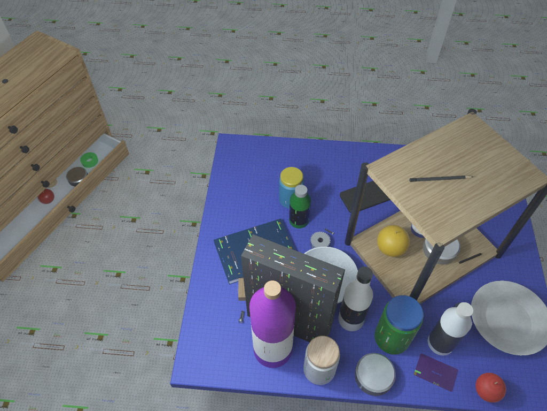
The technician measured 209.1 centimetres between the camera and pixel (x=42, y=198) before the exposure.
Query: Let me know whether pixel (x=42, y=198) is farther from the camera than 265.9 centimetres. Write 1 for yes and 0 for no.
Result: 0
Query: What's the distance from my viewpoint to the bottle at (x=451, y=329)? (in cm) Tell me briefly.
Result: 106.7 centimetres from the camera.
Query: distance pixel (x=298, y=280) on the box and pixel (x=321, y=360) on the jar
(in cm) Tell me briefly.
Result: 19.5 centimetres
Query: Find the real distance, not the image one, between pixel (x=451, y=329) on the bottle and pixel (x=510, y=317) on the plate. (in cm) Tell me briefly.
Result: Straight line: 24.5 centimetres.
